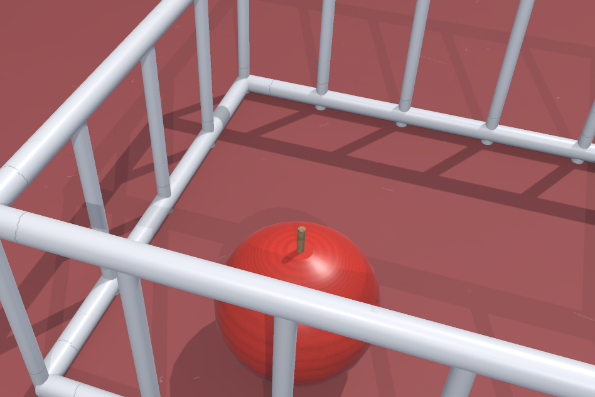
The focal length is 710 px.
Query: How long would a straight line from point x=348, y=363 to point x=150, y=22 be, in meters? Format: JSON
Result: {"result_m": 0.15}
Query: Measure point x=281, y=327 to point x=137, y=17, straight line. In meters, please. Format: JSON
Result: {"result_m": 0.34}
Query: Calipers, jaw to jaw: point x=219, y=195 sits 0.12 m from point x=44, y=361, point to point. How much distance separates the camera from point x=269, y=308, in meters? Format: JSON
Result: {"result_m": 0.18}
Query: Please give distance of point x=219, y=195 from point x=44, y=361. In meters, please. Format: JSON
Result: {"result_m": 0.12}
